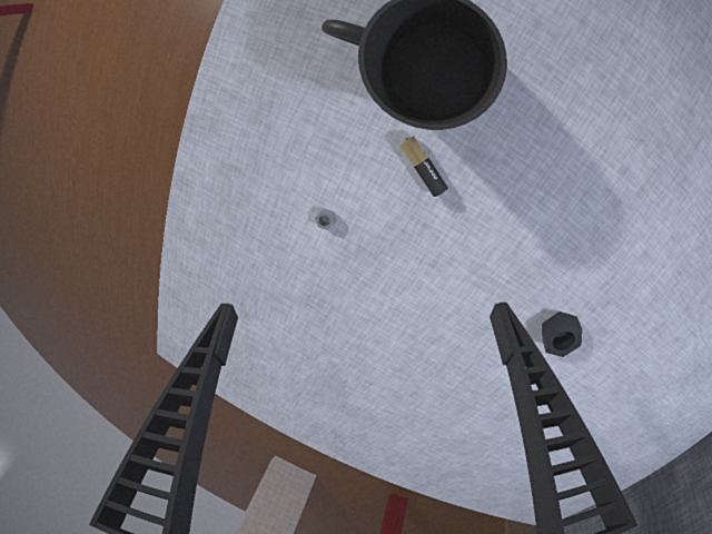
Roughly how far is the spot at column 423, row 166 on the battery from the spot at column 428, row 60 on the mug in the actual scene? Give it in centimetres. 8.3 centimetres
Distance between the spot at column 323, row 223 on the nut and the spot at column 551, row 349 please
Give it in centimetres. 25.3 centimetres
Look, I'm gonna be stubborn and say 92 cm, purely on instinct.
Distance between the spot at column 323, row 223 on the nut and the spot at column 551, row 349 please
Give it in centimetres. 25.3 centimetres
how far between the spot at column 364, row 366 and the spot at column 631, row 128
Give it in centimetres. 36.7 centimetres
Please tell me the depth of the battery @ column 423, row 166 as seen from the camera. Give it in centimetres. 24.6 centimetres
